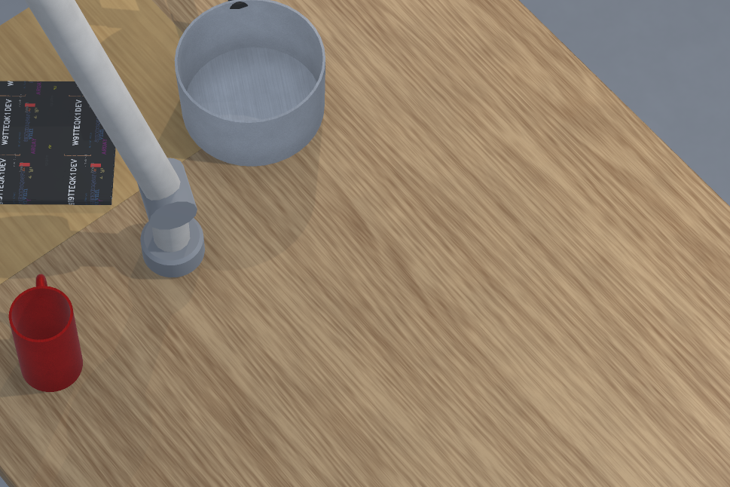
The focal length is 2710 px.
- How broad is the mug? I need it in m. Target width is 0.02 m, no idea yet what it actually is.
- I'd estimate 0.07 m.
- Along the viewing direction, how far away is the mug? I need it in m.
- Roughly 2.96 m from the viewpoint.
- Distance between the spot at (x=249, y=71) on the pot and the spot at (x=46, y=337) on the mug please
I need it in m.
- Around 0.41 m, point to point.
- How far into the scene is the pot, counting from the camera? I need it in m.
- Approximately 3.15 m.
